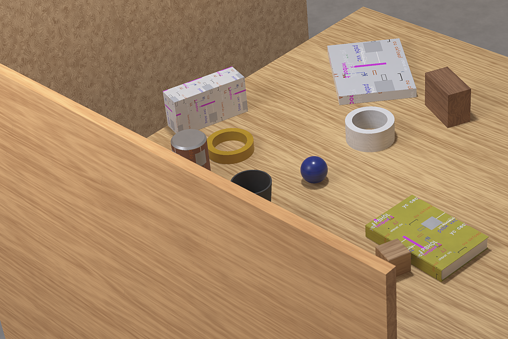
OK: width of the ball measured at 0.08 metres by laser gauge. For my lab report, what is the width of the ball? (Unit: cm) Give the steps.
Real span = 8.0 cm (your figure)
No estimate is needed, so the answer is 8.0 cm.
